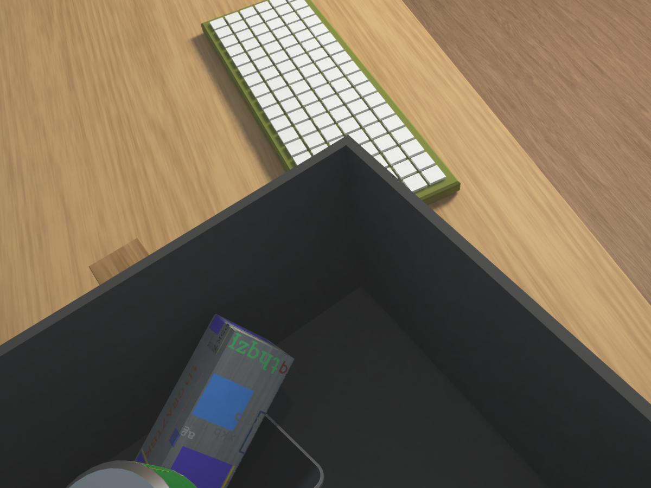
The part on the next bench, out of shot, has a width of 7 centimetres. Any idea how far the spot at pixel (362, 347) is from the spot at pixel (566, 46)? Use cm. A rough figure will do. 173
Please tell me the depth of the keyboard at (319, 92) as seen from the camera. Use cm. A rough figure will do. 64
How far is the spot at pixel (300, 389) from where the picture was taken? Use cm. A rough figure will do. 48
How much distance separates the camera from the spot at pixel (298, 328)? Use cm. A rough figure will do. 50
